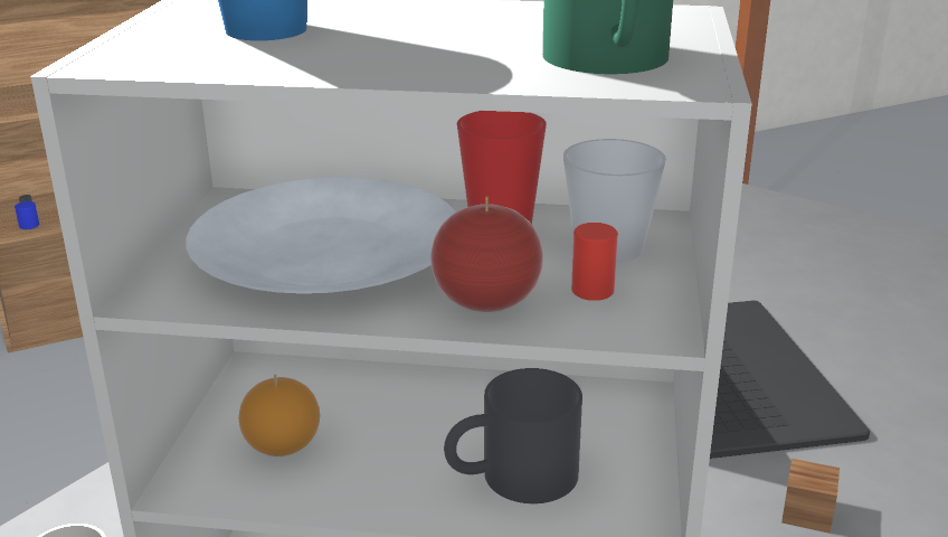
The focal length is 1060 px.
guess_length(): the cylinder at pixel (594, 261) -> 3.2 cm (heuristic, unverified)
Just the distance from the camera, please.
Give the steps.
Real size ≈ 5.6 cm
Edges: (592, 300), (596, 223)
Apparent size = sqrt((596 - 592)^2 + (300 - 223)^2) = 77 px
Distance = focal length * real size / apparent size = 1060 * 5.6 / 77 = 77.1 cm
